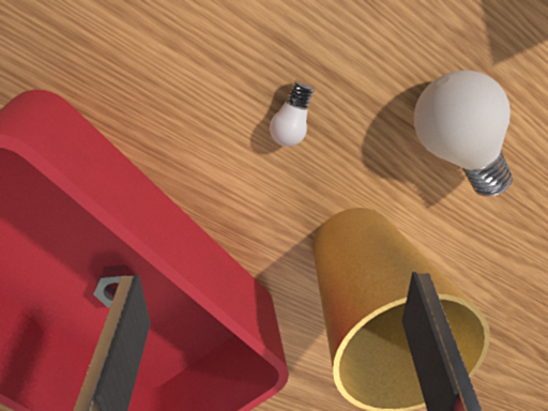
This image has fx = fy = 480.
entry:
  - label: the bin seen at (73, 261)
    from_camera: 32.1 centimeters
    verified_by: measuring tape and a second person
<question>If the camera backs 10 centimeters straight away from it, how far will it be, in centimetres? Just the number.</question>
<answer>42.1</answer>
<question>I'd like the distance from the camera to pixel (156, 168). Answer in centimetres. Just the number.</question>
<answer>30.1</answer>
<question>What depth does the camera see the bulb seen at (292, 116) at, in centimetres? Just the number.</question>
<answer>27.7</answer>
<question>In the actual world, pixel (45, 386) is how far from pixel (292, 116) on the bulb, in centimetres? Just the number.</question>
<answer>23.1</answer>
